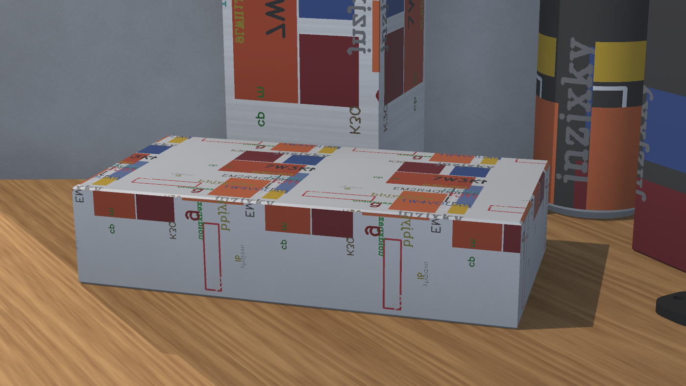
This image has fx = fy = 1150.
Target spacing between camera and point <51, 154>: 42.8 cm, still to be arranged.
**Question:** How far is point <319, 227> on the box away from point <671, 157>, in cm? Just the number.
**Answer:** 13.9

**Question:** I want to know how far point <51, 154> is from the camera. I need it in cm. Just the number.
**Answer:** 55.8

